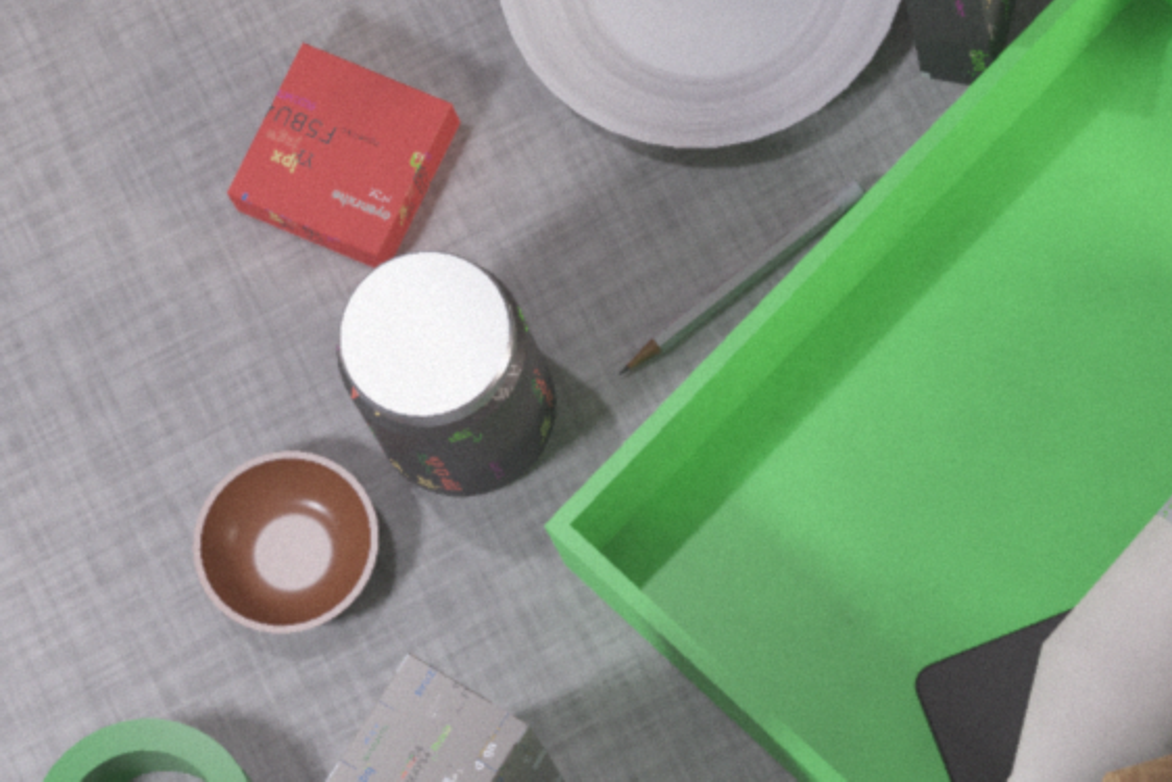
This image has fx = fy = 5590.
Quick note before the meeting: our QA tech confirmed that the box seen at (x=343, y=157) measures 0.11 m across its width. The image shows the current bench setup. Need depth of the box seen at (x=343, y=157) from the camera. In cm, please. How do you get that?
Physical size = 11.0 cm (from the question)
Edges: (265, 117), (421, 195)
Apparent size = sqrt((421 - 265)^2 + (195 - 117)^2) = 174 px
Distance = focal length * physical size / apparent size = 5590 * 11.0 / 174 = 353.4 cm
